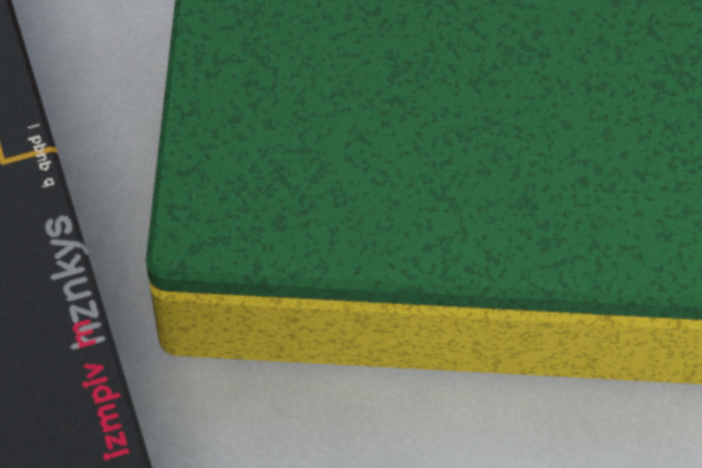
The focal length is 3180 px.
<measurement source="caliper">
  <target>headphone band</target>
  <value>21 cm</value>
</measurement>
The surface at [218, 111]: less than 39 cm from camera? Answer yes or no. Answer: No.
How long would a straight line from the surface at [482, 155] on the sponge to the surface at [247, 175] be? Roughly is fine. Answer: 3 cm.
